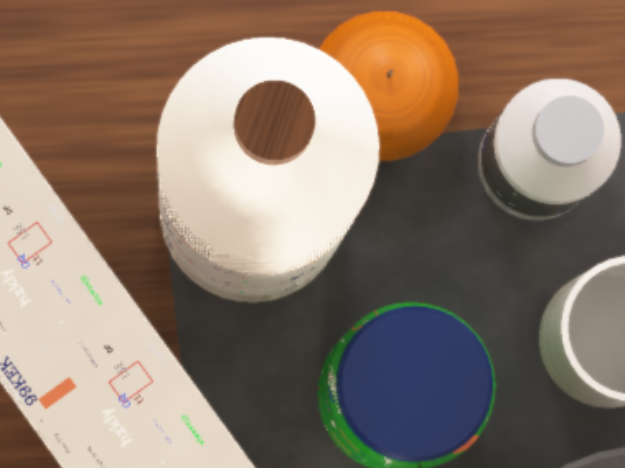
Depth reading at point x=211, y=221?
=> 1104 millimeters
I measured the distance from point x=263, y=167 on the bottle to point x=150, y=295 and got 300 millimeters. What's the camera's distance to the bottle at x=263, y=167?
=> 1079 millimeters
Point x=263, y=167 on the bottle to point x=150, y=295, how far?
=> 300 millimeters
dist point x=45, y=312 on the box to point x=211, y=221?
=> 82 millimeters
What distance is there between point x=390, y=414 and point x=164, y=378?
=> 189 millimeters
